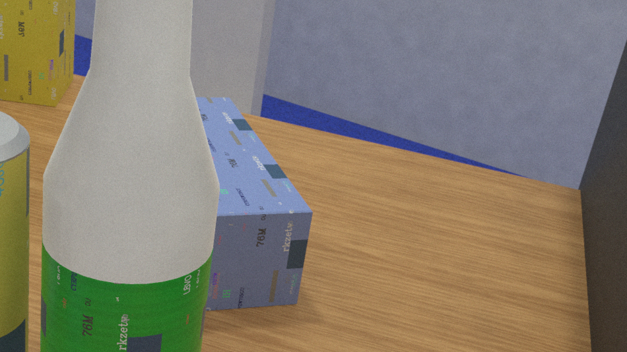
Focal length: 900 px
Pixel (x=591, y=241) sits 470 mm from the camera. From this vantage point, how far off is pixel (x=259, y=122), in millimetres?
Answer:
576
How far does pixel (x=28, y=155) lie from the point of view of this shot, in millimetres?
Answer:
266
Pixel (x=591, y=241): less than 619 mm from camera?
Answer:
yes
